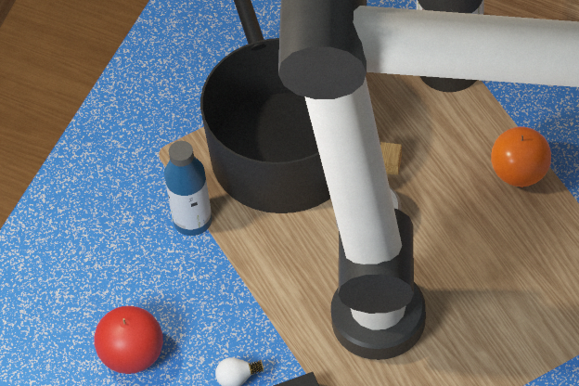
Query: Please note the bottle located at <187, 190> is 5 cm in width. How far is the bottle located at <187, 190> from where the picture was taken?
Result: That's 277 cm.
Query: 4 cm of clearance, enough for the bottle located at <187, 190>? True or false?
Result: False.
